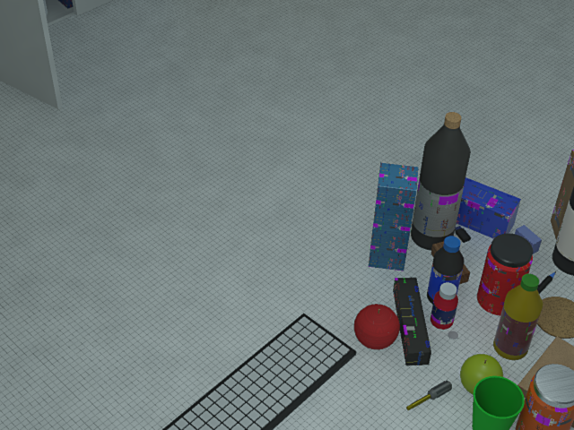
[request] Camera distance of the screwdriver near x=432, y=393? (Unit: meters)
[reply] 1.64 m.
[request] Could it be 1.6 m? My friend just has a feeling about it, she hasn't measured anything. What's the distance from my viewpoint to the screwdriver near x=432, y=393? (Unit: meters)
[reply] 1.64 m.
